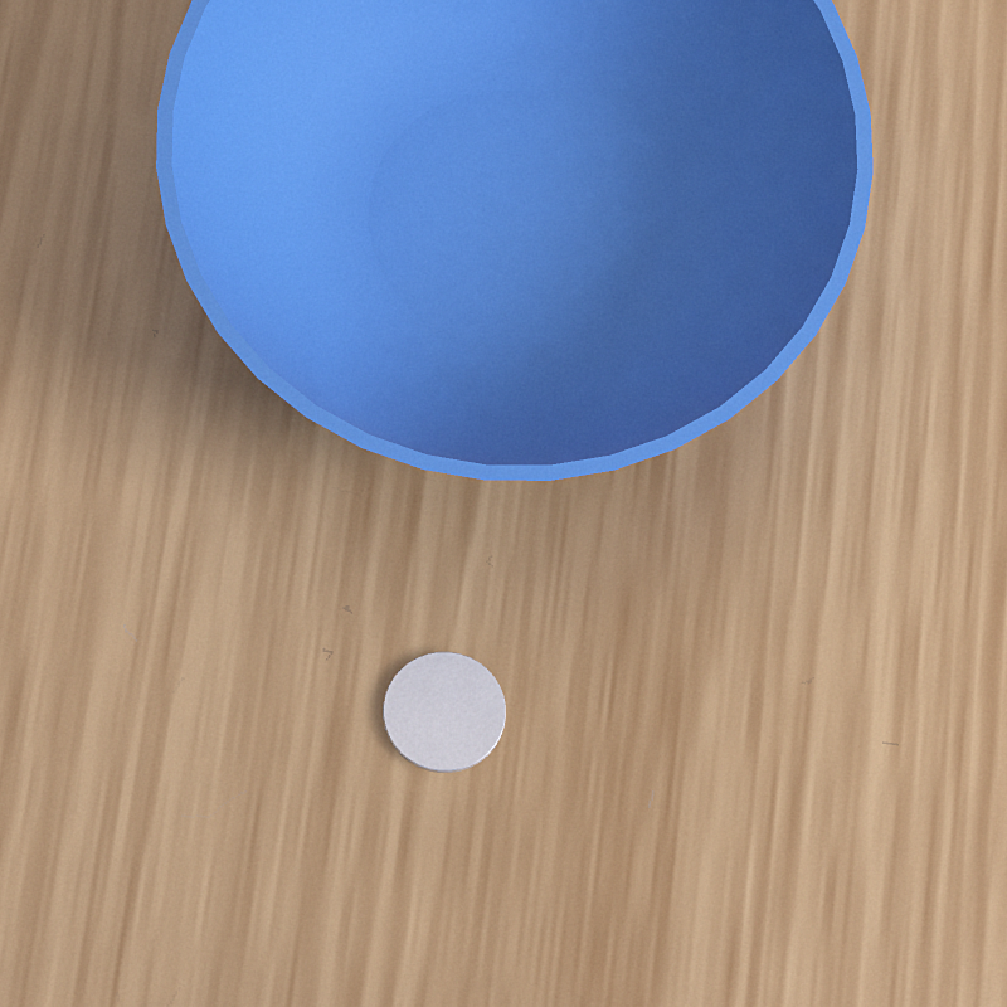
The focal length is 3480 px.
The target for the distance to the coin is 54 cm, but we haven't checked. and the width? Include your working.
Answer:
Distance from the camera ≈ 67.3 cm
Edge pixels: (383, 712), (505, 712)
Size in the image = 505 − 383 = 122 px
Physical size = distance from the camera × size in the image / focal length = 67.3 × 122 / 3480 = 2.4 cm
